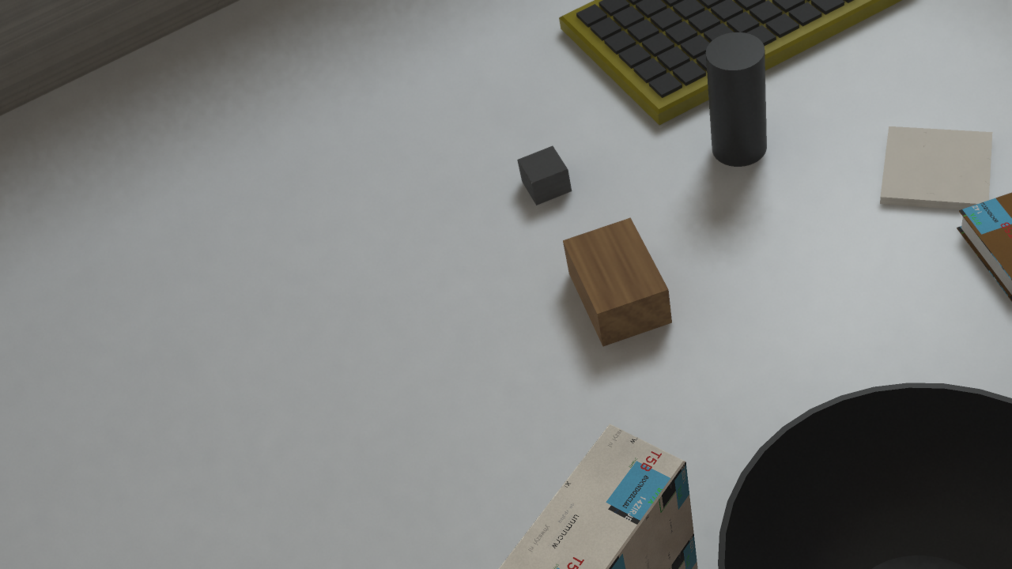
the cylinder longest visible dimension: 9 cm
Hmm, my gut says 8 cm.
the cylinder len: 9 cm
